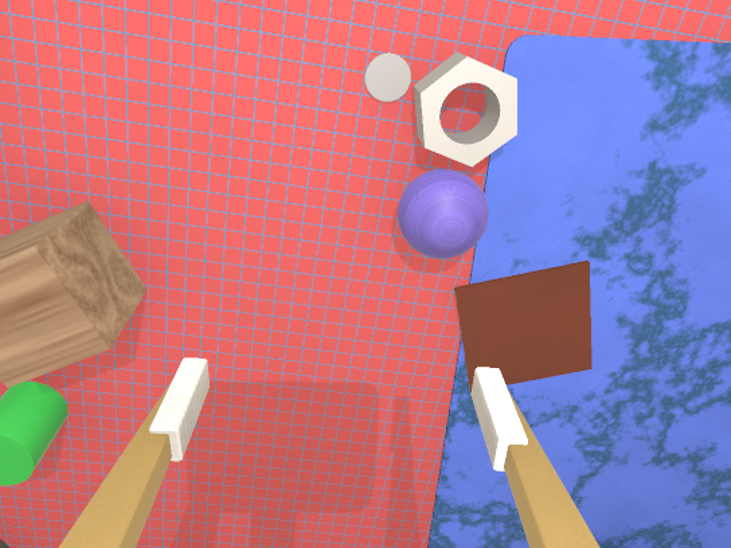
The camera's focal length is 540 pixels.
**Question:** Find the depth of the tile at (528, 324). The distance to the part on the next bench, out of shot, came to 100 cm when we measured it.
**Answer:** About 29.2 cm

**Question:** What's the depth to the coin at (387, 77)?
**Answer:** About 23.1 cm

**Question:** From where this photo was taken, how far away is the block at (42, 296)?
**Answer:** About 21.5 cm

